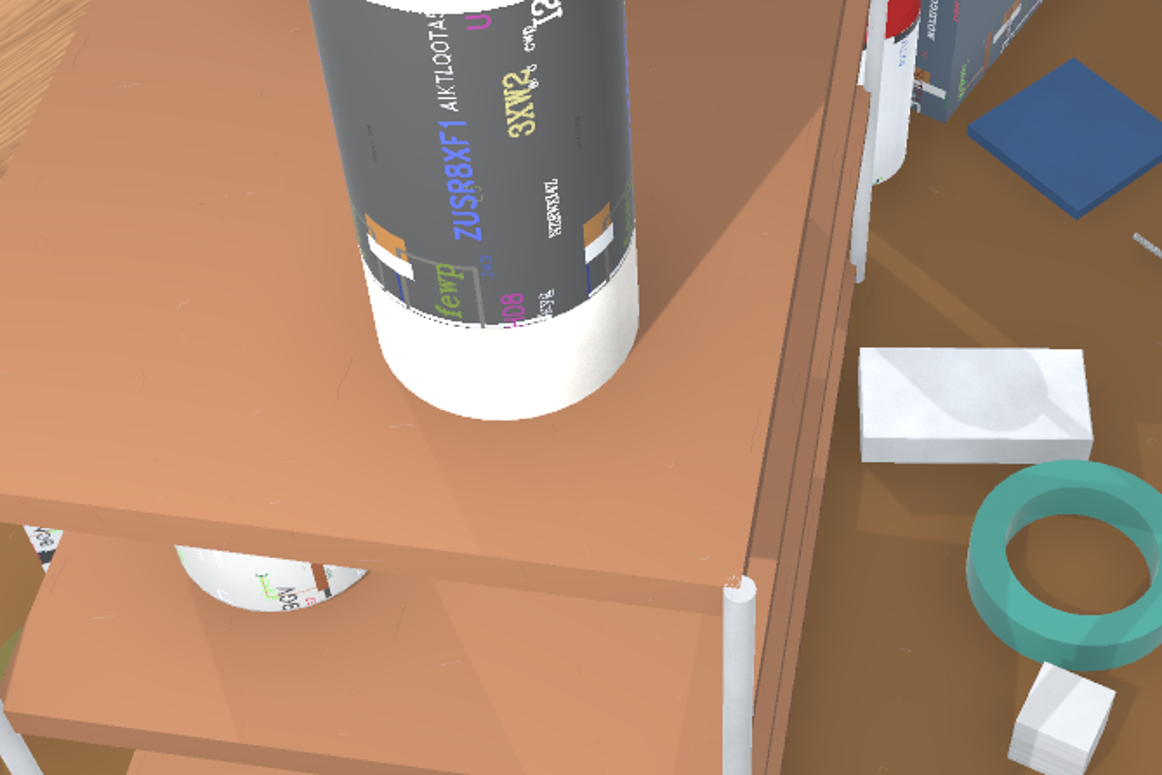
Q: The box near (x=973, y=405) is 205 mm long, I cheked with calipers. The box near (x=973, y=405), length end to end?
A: 205 mm
